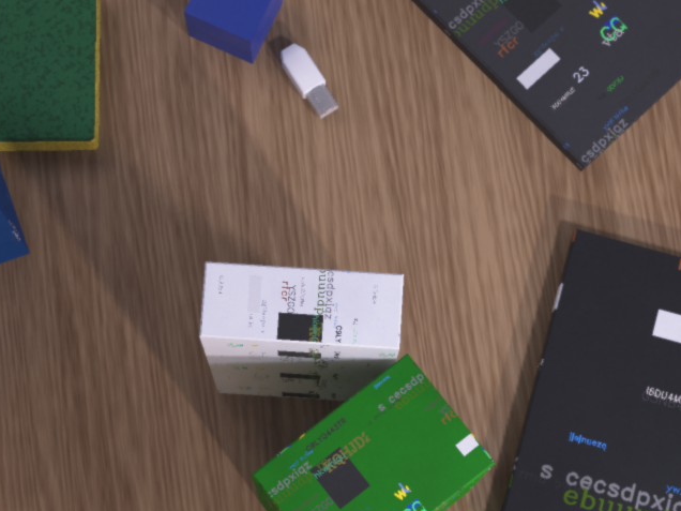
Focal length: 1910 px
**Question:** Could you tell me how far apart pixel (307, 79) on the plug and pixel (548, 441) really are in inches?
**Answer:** Around 9.4in

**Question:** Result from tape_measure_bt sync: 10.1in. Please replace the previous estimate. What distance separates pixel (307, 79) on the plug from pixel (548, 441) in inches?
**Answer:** 10.1in

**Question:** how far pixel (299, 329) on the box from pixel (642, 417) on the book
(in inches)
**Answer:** Around 10.6in

